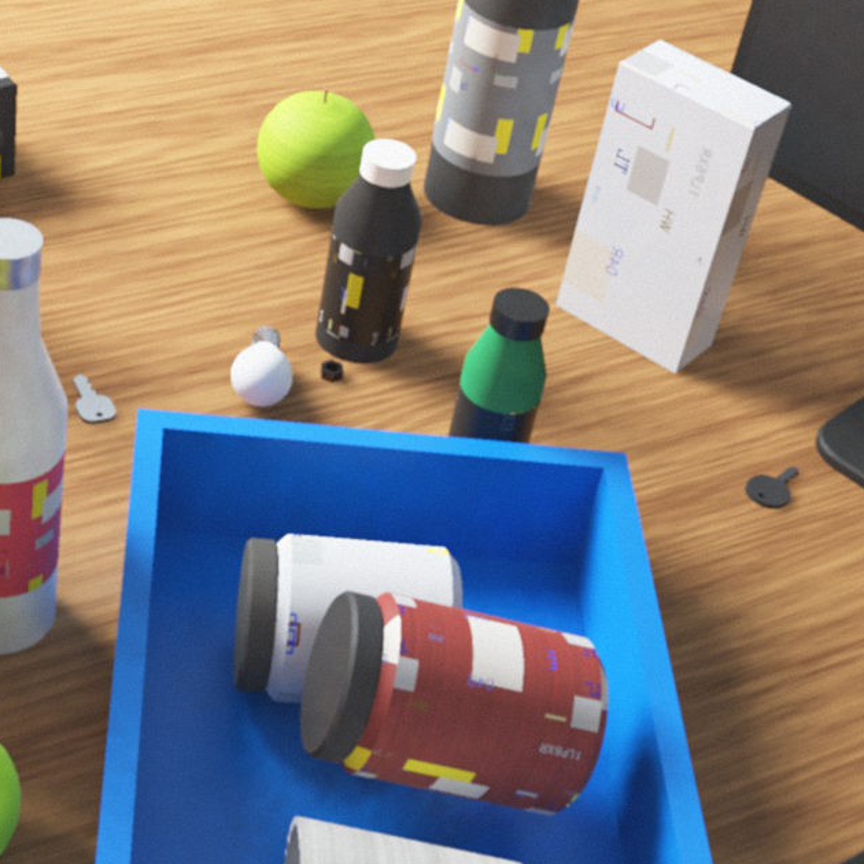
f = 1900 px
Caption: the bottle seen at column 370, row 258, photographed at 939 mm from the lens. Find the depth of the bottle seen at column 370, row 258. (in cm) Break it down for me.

Depth ~ 93.9 cm (your figure)
So the depth is 93.9 cm.
